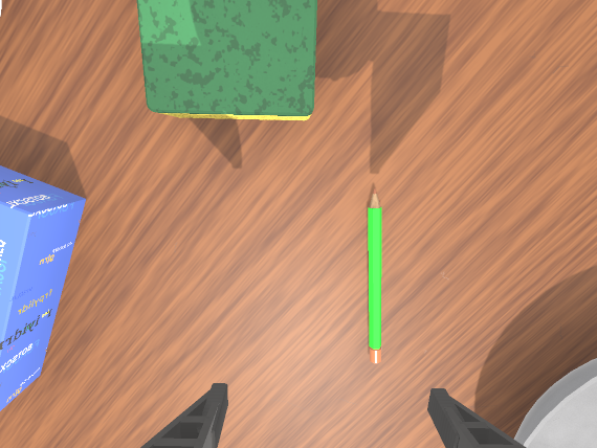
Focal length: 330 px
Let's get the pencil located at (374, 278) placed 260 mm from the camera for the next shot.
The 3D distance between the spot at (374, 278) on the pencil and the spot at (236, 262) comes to 80 mm.
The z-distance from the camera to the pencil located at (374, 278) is 188 mm.
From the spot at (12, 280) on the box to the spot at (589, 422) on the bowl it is 348 mm.
